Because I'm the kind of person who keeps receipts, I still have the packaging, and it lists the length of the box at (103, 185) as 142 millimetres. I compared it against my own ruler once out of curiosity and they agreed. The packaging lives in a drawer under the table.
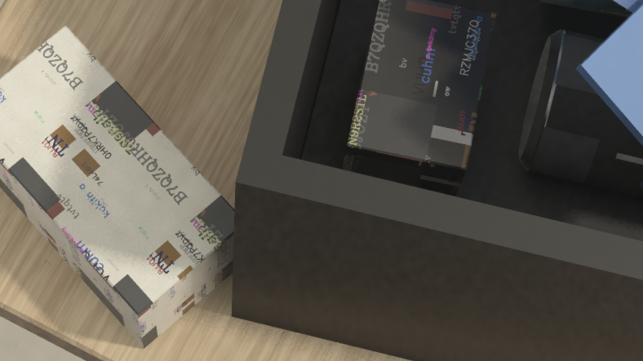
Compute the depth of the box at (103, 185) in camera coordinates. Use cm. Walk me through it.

Real size = 14.2 cm (your figure)
Endpoints: (6, 73), (204, 296)
Size in pixels = sqrt((204 - 6)^2 + (296 - 73)^2) = 298 px
Focal length ≈ 1980 px
Distance = focal length * real size / size in pixels = 1980 * 14.2 / 298 = 94.3 cm
